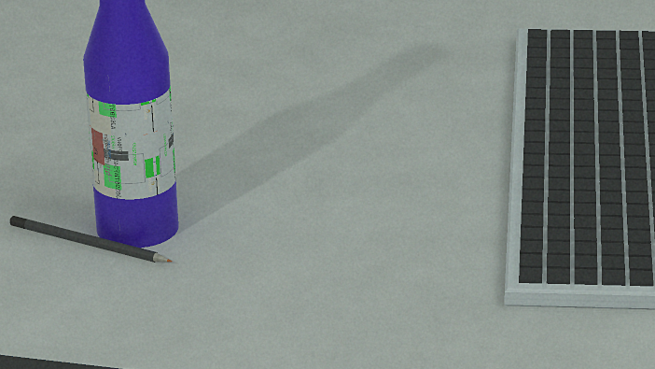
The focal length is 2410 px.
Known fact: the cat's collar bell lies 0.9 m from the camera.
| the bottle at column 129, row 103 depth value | 1.7 m |
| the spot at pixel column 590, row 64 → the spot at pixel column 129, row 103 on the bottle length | 0.4 m |
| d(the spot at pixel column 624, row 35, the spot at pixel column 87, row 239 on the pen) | 0.5 m |
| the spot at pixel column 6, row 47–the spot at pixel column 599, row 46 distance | 0.5 m |
